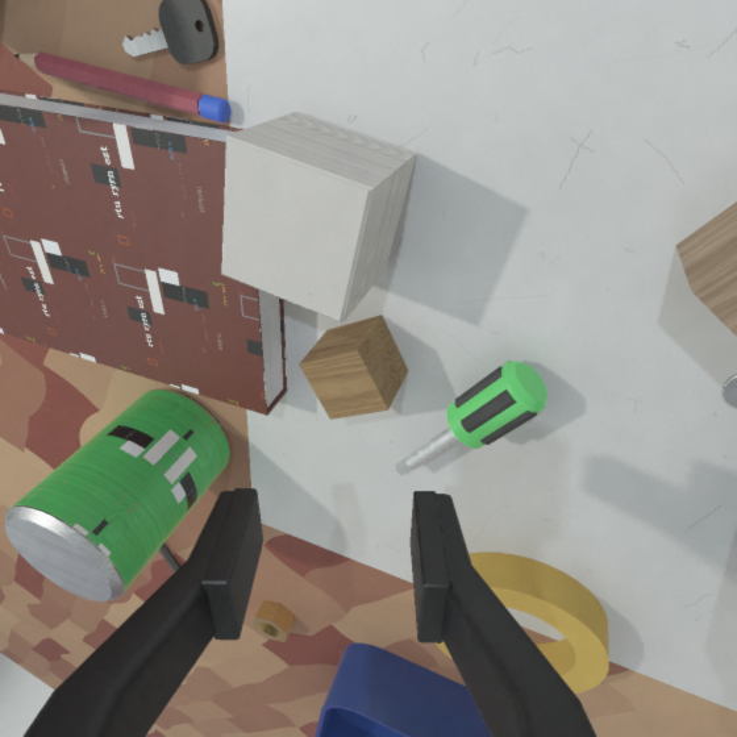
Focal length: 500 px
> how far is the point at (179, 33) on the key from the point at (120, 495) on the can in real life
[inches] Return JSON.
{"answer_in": 8.6}
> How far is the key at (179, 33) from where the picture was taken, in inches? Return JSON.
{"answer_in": 7.8}
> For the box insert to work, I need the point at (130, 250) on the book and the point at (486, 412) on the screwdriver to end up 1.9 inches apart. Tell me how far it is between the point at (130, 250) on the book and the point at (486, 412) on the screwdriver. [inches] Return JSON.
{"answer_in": 7.2}
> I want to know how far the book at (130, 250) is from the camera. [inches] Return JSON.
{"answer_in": 9.5}
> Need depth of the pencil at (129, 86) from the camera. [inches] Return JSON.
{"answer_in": 8.4}
